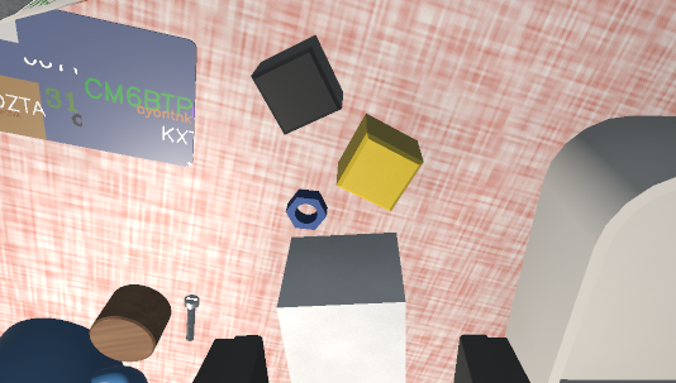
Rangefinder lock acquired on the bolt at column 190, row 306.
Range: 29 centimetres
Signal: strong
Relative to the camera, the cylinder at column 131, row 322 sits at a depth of 27 centimetres.
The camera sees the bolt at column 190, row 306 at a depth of 29 centimetres.
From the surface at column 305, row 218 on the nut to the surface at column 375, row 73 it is 9 centimetres.
